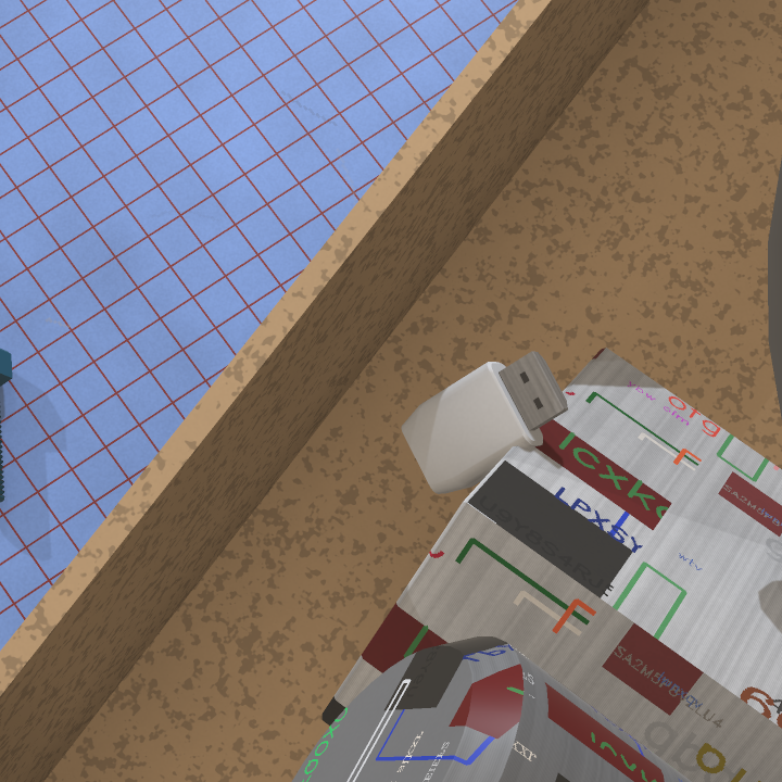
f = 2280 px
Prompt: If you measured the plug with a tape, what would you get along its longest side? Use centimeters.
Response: 3.4 centimeters.

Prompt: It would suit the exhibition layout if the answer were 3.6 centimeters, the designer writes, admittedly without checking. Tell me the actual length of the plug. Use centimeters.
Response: 3.4 centimeters.

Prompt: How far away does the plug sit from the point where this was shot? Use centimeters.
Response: 47.5 centimeters.

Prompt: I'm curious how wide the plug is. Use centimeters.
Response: 1.8 centimeters.

